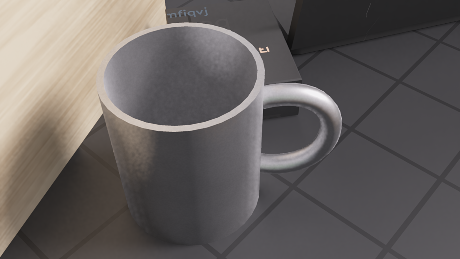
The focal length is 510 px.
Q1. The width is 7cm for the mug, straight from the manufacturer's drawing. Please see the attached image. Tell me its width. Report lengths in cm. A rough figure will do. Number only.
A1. 7

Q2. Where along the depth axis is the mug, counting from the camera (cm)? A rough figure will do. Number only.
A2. 17

